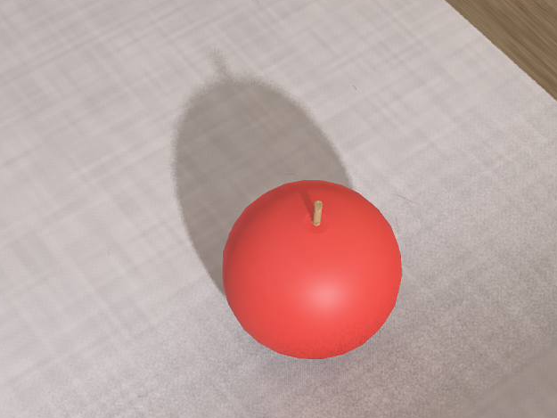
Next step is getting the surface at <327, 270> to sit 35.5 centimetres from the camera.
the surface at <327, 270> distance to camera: 40.5 centimetres.
